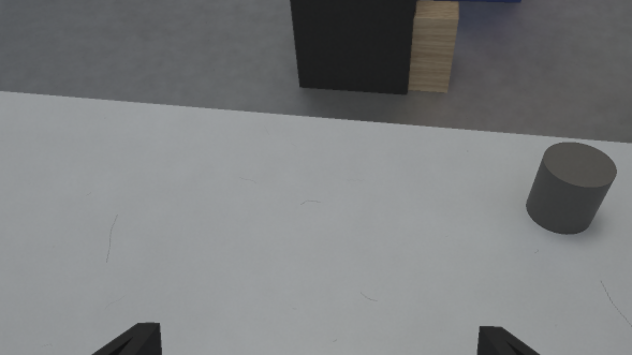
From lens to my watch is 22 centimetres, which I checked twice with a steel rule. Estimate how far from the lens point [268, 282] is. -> 19.5 centimetres
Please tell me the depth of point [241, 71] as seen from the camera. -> 155.4 centimetres
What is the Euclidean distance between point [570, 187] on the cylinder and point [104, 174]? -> 22.8 centimetres
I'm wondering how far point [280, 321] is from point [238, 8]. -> 192.4 centimetres
